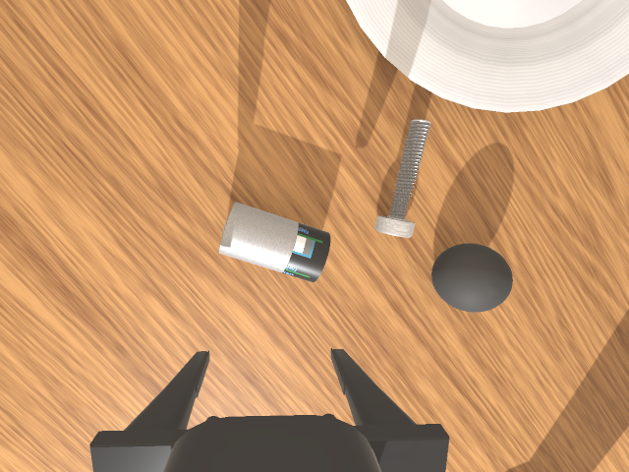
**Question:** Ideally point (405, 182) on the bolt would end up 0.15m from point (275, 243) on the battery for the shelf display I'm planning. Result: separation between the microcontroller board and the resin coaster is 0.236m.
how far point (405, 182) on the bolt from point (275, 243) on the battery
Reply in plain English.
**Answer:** I get 0.088m.

